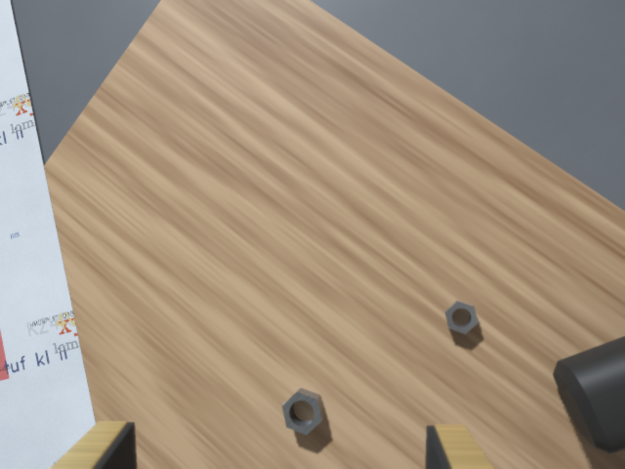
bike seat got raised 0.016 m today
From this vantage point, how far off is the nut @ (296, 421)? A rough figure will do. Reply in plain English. The z-distance from the camera to the nut @ (296, 421) is 0.18 m.
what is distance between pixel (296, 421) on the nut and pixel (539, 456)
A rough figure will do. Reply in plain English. In the real scene, pixel (296, 421) on the nut and pixel (539, 456) are separated by 0.08 m, point to point.
